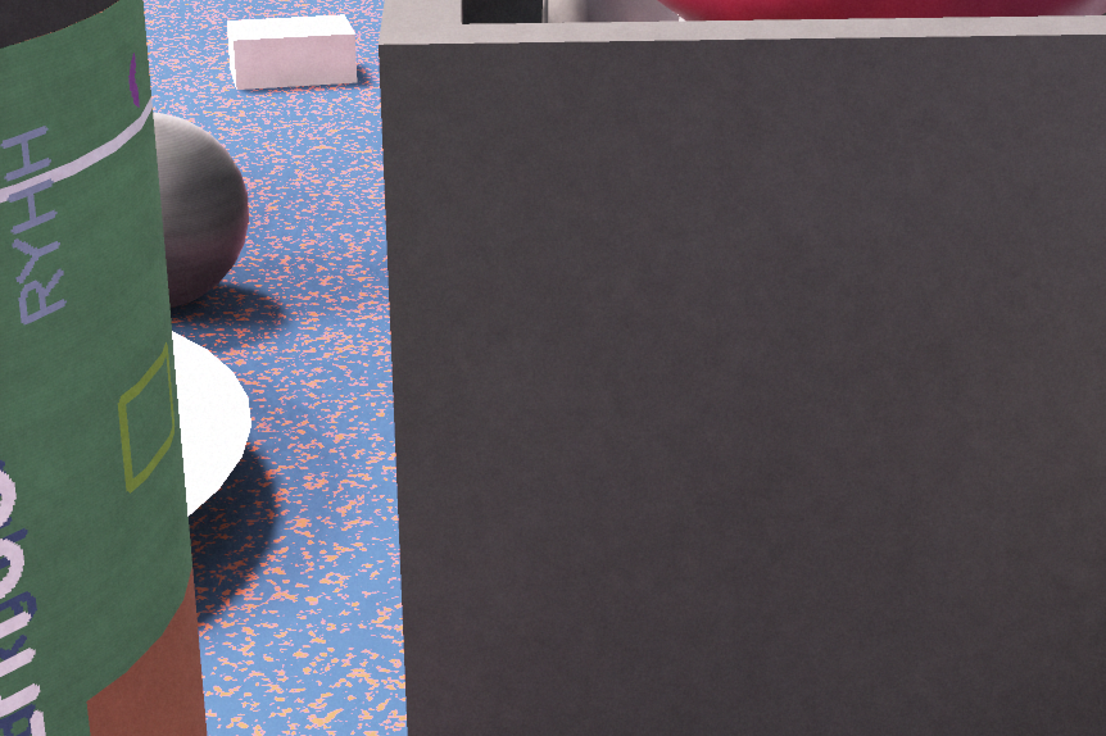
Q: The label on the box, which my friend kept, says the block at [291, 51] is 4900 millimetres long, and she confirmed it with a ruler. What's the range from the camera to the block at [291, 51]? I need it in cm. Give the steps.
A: 4900 millimetres can't be right, so I'll go by the picture.
Physical size ≈ 4.3 cm
Opposite edges: (230, 55), (354, 48)
Apparent size = √((354 - 230)² + (55 - 48)²) = 124 px
Focal length ≈ 2020 px
Distance from the camera = focal length × physical size / apparent size = 2020 × 4.3 / 124 = 70.0 cm
